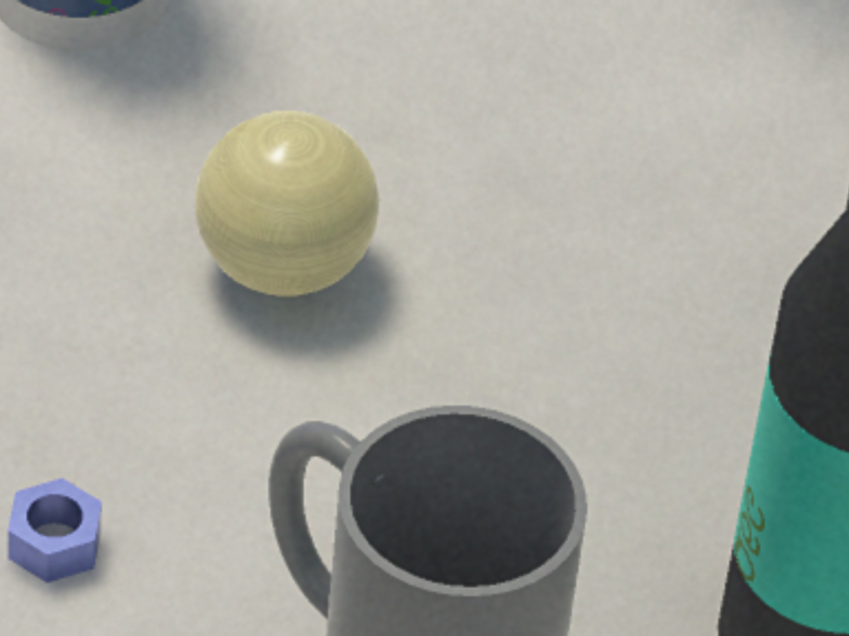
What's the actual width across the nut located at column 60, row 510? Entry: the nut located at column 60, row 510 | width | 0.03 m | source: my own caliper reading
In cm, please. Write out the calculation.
Actual size ≈ 3.0 cm (as stated)
No estimate is needed, so the answer is 3.0 cm.
